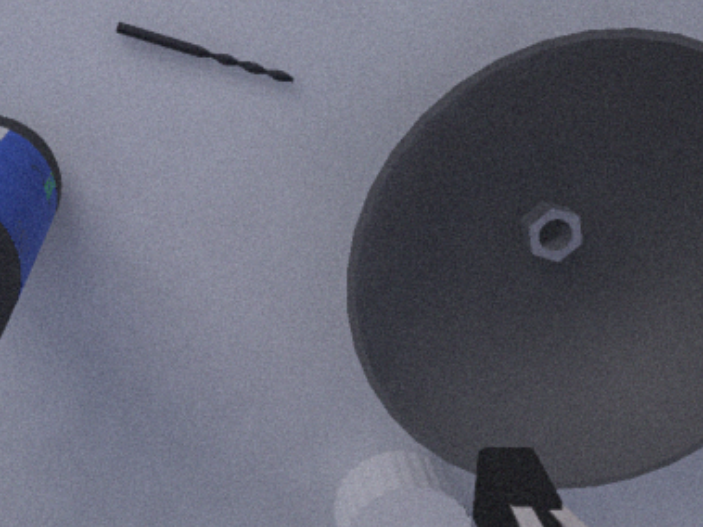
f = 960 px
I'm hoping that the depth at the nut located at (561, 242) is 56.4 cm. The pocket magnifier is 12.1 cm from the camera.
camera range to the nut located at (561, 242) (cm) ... 37.9
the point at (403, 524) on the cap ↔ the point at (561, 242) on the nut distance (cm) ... 12.9
